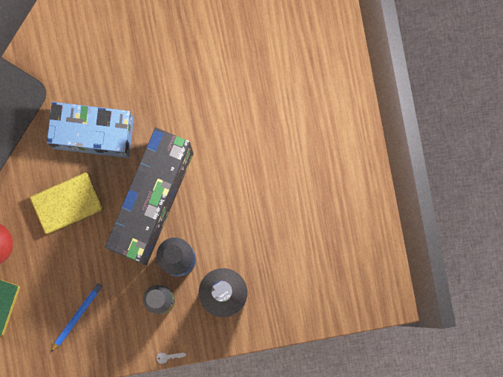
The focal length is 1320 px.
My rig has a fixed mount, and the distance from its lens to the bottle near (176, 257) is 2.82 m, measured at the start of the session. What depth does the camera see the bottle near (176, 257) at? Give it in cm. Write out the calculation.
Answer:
Depth ≈ 282.0 cm (your figure)
Answer: 282.0 cm
